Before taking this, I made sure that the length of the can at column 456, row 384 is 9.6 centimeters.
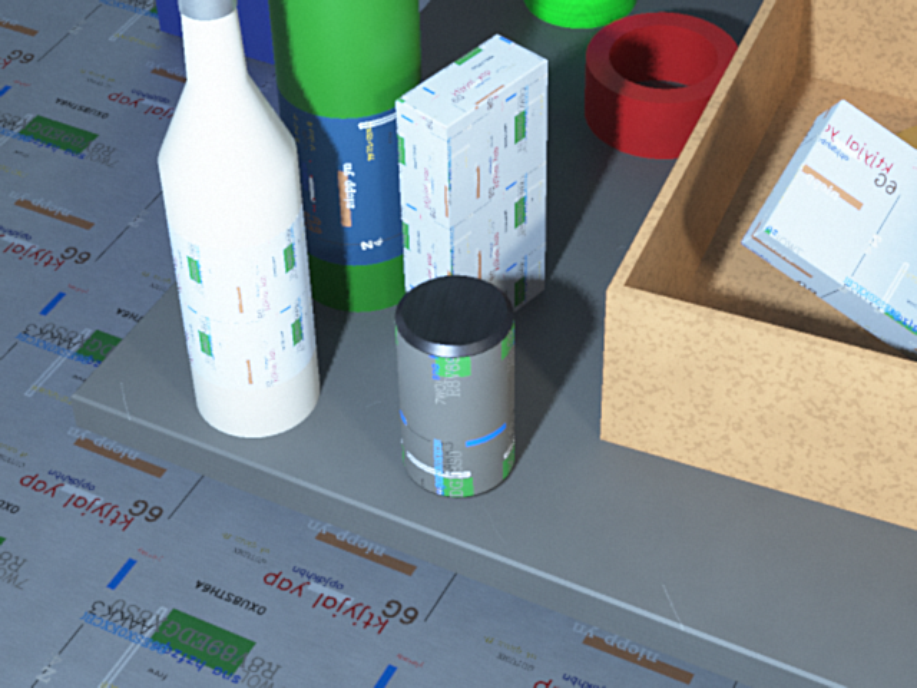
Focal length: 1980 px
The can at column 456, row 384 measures 4.7 centimeters across.
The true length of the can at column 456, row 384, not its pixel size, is 9.6 centimeters.
